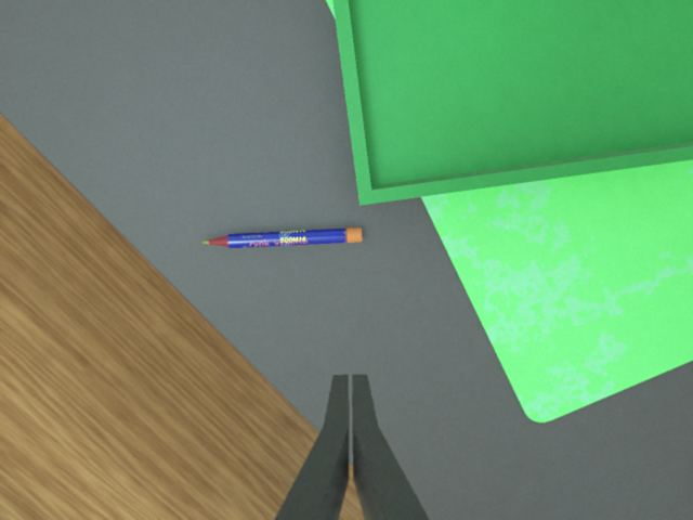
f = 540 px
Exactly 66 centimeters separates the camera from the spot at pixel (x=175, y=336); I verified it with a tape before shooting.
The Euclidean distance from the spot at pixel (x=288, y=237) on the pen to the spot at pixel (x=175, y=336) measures 39.8 centimeters.
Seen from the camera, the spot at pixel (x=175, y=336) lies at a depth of 66 centimeters.
